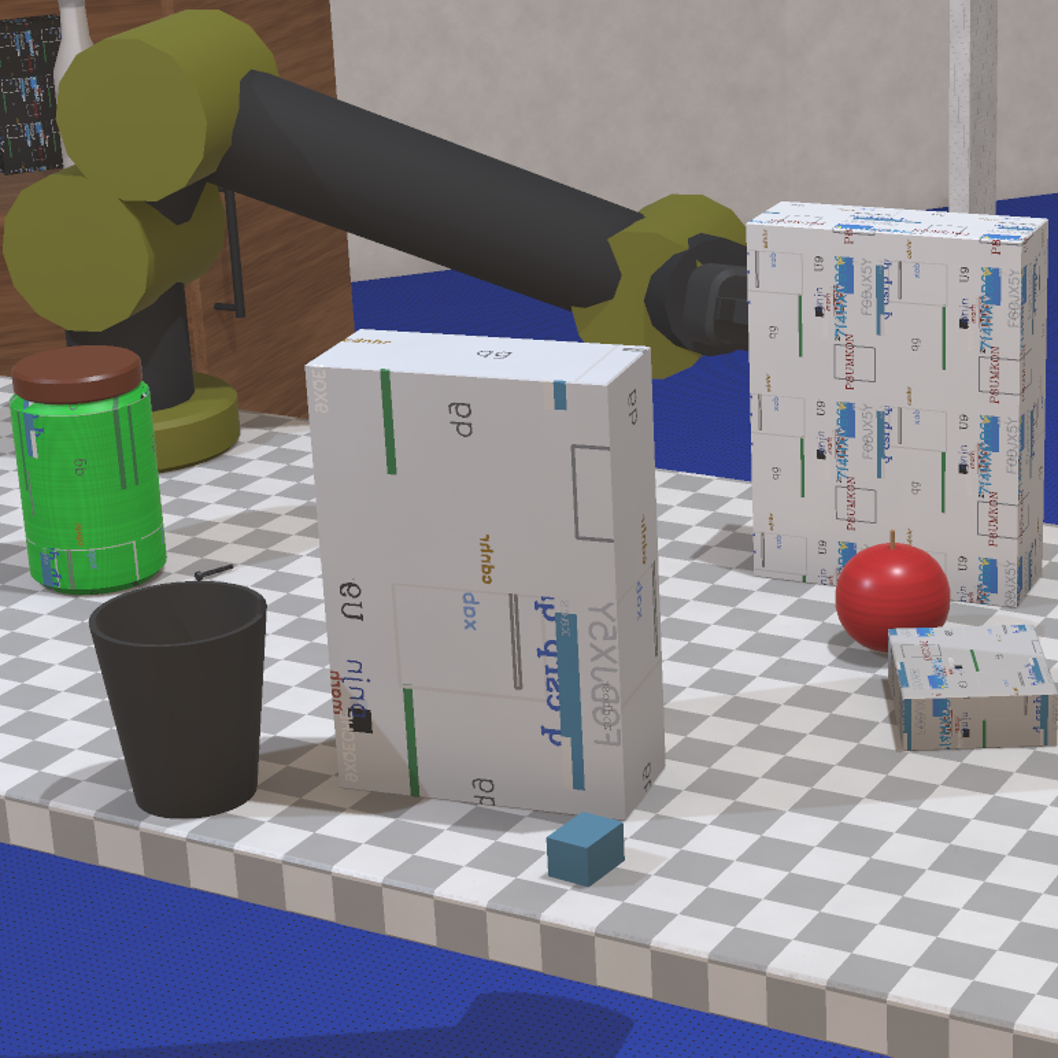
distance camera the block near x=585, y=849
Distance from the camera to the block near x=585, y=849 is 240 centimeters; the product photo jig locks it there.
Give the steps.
Depth ≈ 240.0 cm (your figure)
Answer: 240.0 cm
